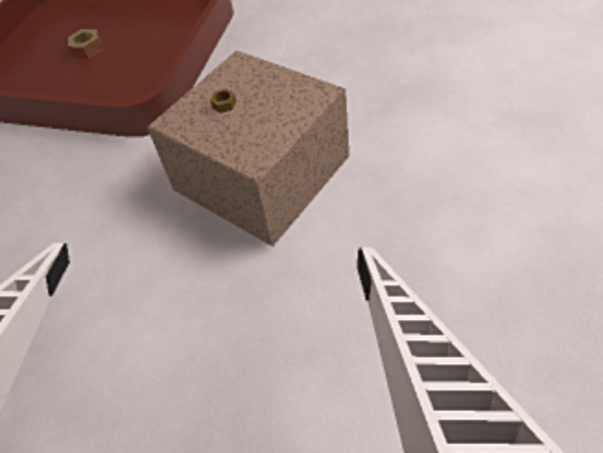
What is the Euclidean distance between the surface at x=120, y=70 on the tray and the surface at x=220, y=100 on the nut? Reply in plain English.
I get 126 mm.
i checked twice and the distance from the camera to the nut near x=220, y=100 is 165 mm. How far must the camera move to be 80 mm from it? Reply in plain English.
It works out to 85 mm.
